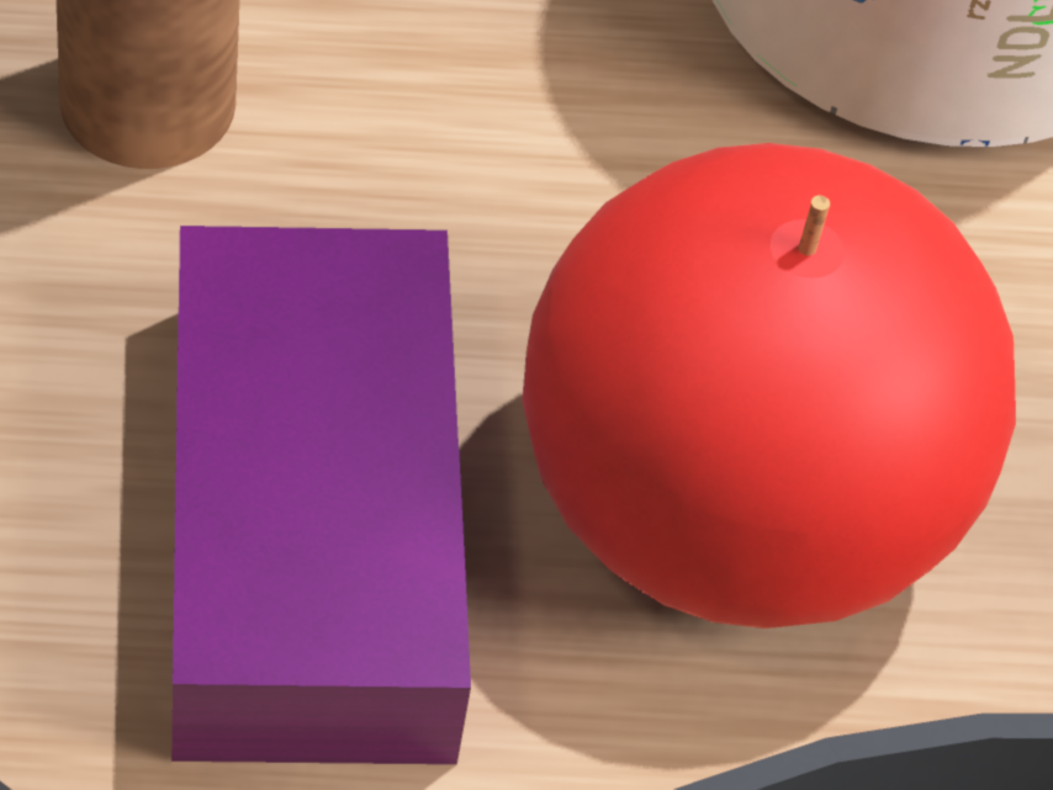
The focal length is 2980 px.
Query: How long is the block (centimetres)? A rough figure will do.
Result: 8 cm
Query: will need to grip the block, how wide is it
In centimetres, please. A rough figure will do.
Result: 4 cm
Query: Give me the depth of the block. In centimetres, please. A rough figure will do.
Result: 44 cm
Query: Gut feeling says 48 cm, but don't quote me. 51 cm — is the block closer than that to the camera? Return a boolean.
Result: true
